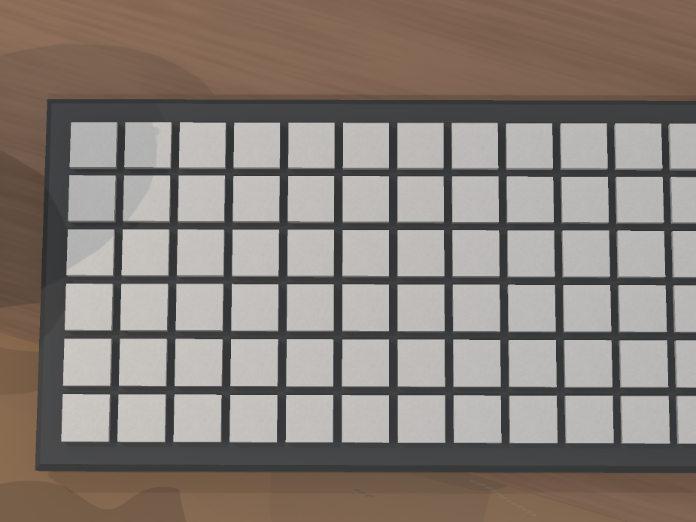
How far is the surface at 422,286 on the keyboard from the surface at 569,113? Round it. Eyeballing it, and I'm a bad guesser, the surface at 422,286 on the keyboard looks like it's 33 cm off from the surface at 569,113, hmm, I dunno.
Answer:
Approximately 8 cm.
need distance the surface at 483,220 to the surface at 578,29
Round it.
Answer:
I get 8 cm.
